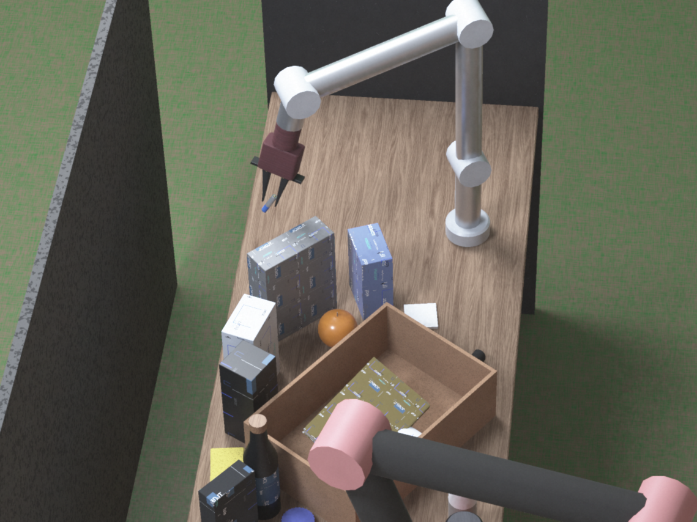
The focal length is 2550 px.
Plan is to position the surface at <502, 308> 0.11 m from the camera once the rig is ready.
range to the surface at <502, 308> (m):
4.79
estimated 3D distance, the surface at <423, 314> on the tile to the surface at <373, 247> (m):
0.17
